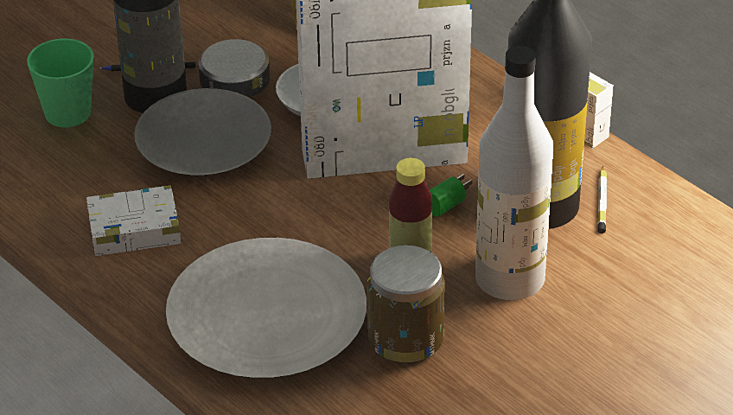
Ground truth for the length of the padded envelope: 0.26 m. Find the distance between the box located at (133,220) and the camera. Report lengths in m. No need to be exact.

2.3 m.

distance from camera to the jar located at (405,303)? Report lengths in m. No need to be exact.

2.1 m.

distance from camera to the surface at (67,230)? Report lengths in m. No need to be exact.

2.3 m.

